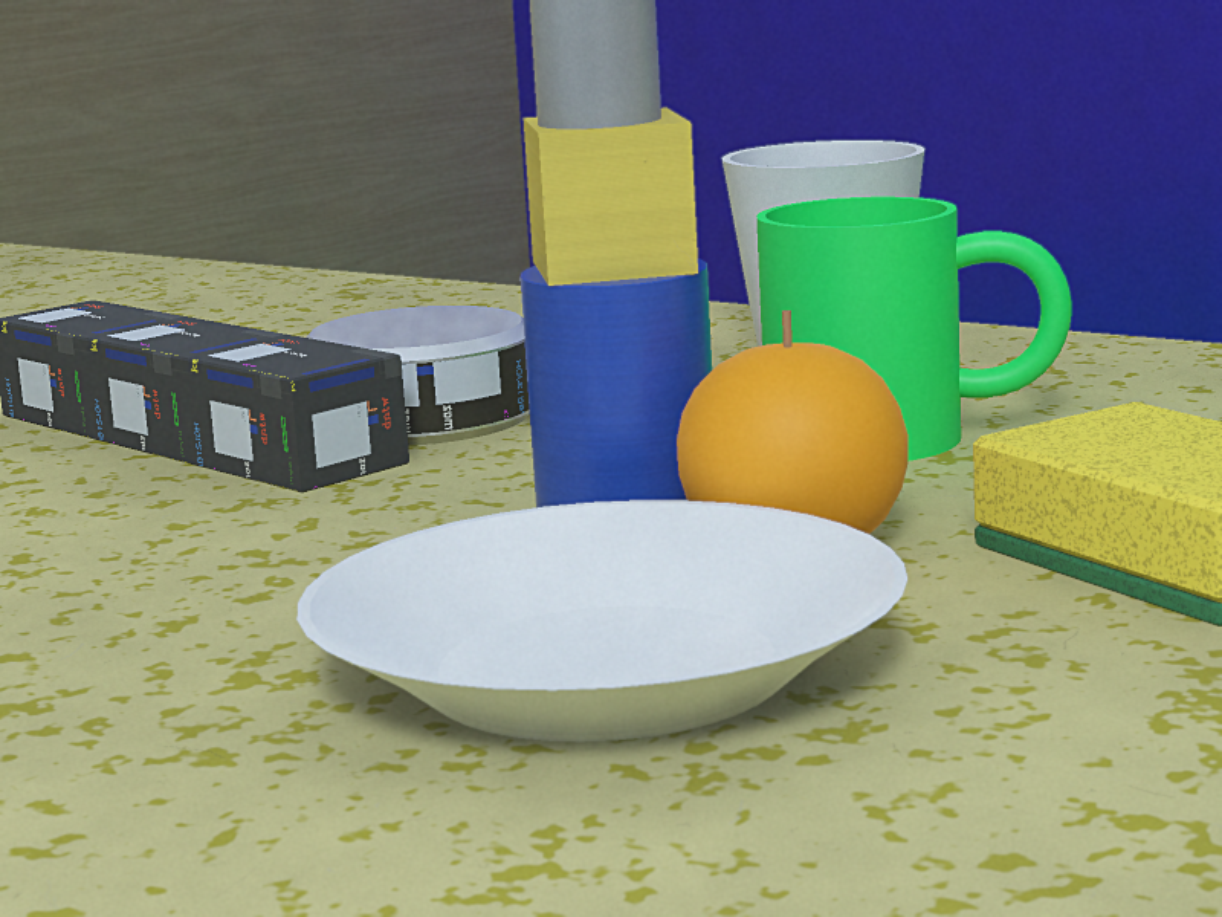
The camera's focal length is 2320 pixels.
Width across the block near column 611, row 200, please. 1.9 inches
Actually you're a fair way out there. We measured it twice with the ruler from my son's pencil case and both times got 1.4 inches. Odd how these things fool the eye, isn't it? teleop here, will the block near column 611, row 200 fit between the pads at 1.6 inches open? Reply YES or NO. YES
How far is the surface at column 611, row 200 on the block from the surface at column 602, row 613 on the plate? 3.6 inches
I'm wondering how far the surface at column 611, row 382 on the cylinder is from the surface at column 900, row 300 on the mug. 3.5 inches
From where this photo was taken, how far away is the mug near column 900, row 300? 21.1 inches
